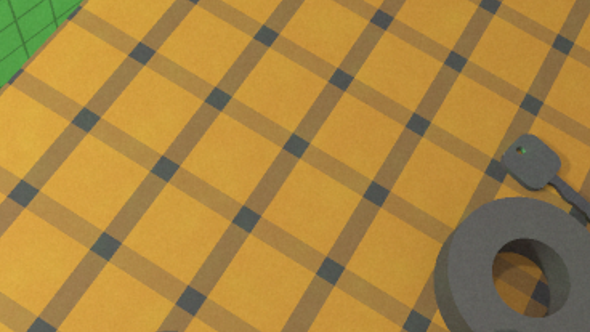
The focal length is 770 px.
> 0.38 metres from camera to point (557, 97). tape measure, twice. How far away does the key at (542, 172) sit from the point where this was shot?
about 0.357 metres
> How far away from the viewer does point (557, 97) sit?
0.38 metres
